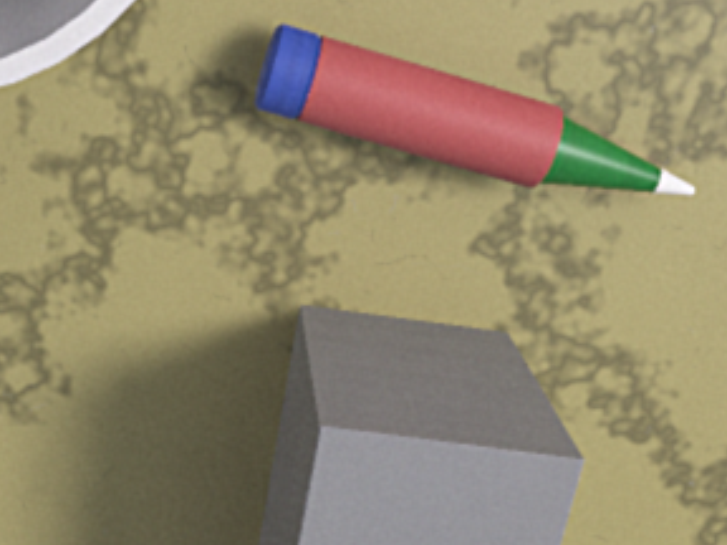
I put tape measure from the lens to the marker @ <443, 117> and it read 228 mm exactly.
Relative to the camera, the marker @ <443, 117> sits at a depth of 228 mm.
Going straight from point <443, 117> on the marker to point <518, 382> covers 53 mm.
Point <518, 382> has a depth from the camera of 234 mm.
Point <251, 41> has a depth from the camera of 236 mm.
